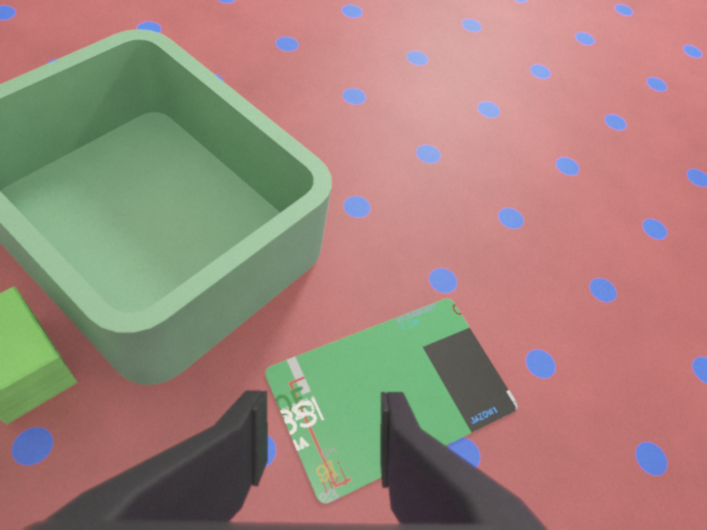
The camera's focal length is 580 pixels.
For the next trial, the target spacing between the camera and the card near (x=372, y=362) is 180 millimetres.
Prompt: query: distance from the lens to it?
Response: ~227 millimetres

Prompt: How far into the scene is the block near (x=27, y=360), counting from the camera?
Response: ~185 millimetres

